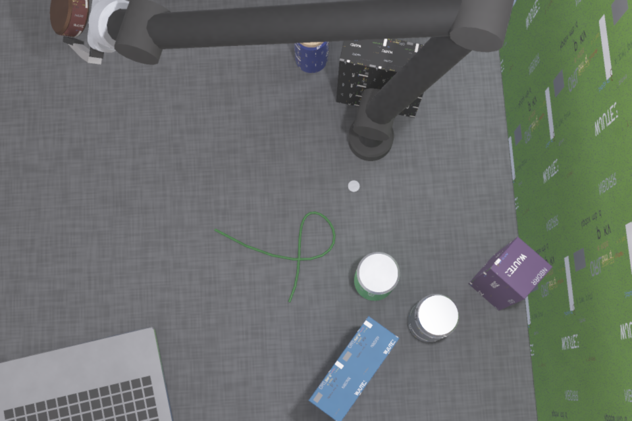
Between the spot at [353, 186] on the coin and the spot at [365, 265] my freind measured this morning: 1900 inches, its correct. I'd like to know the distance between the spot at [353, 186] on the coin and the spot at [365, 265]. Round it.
1900 inches can't be right. It looks like about 8 inches.
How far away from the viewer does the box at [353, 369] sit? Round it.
Its depth is about 54 inches.
